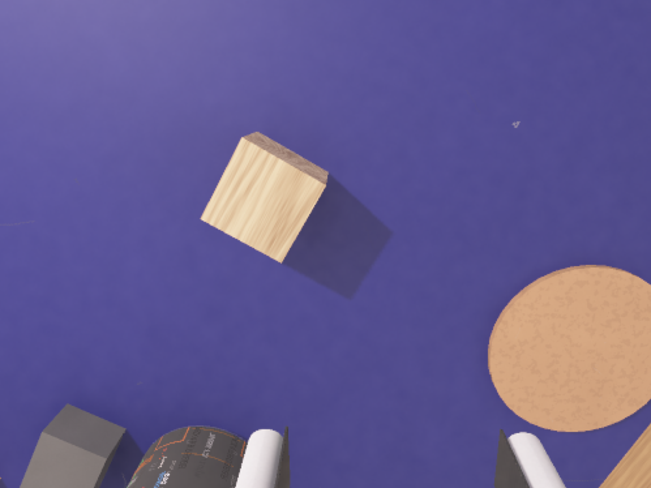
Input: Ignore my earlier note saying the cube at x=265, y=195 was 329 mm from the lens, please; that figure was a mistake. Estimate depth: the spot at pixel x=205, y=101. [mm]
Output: Estimated at 222 mm.
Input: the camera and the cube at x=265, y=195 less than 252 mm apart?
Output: Yes.
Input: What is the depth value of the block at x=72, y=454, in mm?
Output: Its depth is about 250 mm.
